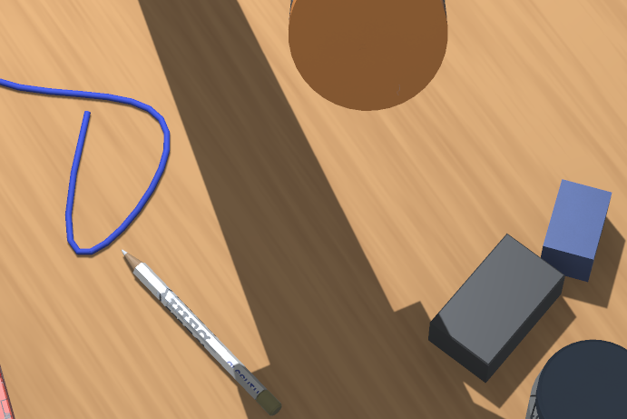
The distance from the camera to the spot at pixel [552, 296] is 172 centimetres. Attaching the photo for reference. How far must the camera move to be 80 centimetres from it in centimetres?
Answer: 92 centimetres
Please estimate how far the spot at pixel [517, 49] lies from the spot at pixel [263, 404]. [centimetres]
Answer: 34 centimetres
